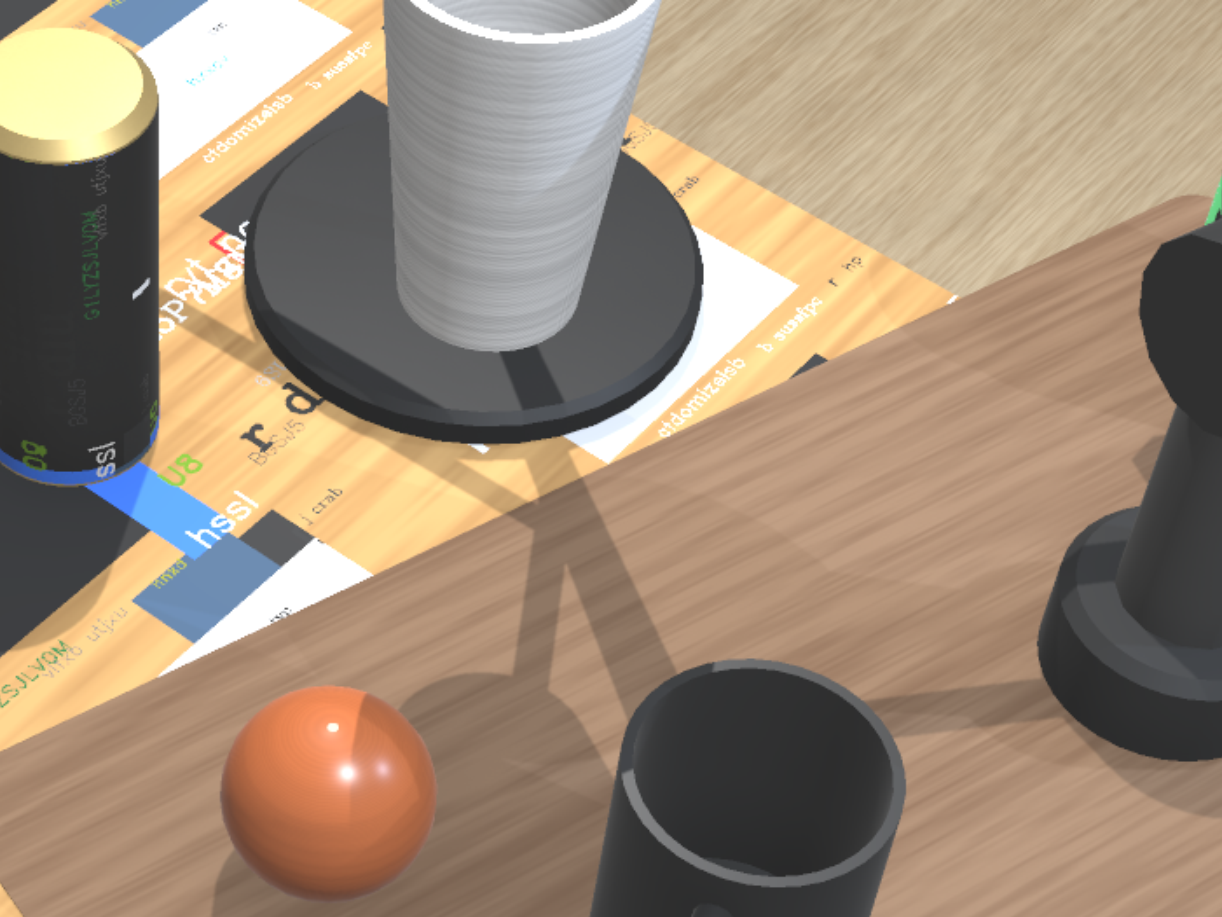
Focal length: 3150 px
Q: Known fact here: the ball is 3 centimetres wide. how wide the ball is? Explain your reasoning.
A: Real size ≈ 3.0 cm (as stated)
No estimate is needed, so the answer is 3.0 cm.
